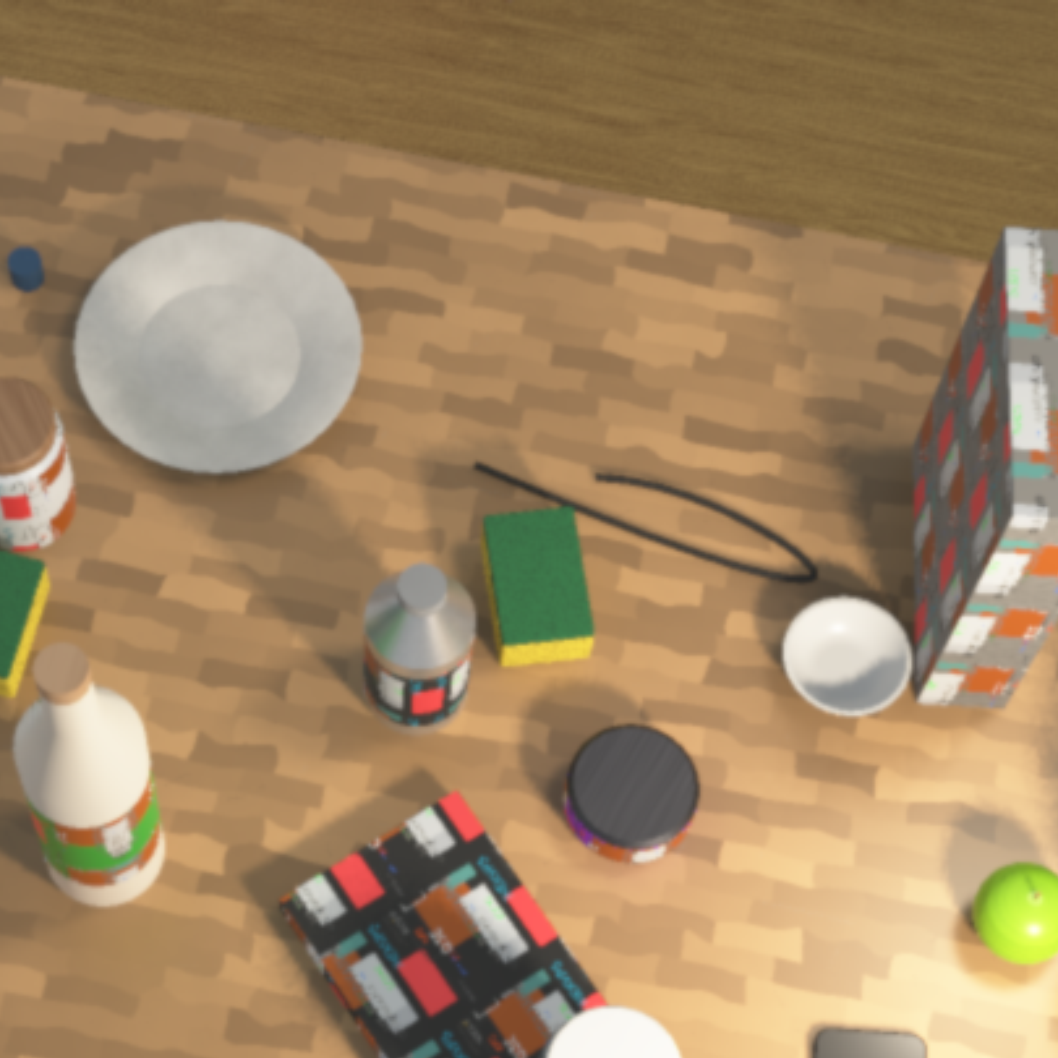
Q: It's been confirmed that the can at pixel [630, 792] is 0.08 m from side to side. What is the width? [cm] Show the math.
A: Real span = 8.0 cm (your figure)
Answer: 8.0 cm
